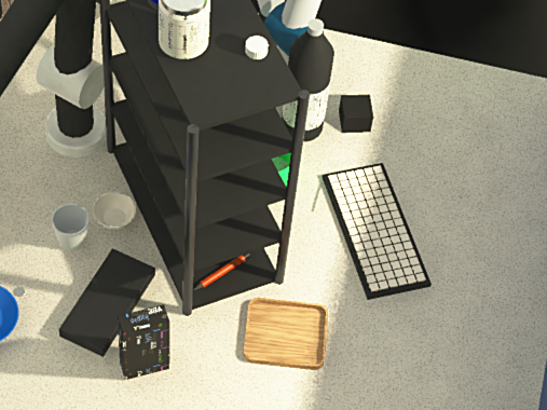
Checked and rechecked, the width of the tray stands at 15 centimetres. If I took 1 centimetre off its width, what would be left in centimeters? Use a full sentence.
That would be 14 centimetres.
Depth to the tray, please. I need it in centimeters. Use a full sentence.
The distance between the lens and the tray is 266 centimetres.
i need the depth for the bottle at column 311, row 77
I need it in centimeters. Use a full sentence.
In camera coordinates, the bottle at column 311, row 77 has a depth of 274 centimetres.
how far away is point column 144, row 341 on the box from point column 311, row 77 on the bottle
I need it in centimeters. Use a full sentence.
Going straight from point column 311, row 77 on the bottle to point column 144, row 341 on the box covers 63 centimetres.
